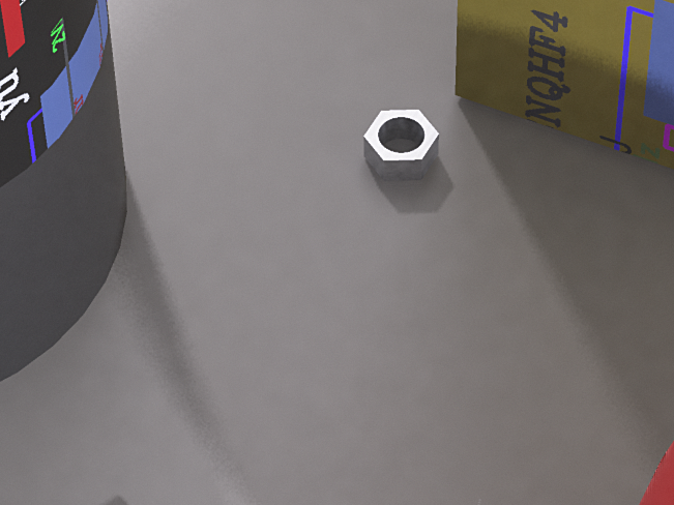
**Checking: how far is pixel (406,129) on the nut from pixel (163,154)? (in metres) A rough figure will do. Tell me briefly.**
0.04 metres

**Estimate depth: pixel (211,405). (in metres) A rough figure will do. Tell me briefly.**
Estimated at 0.42 metres.

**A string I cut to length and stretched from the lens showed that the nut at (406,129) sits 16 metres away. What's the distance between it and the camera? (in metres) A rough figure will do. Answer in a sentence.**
It looks closer to 0.45 metres, so I'd double-check that 16 metres.

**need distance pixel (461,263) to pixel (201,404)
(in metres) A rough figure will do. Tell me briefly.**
The distance is about 0.04 metres.

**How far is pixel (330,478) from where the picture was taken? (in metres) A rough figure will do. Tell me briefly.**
It's 0.42 metres away.

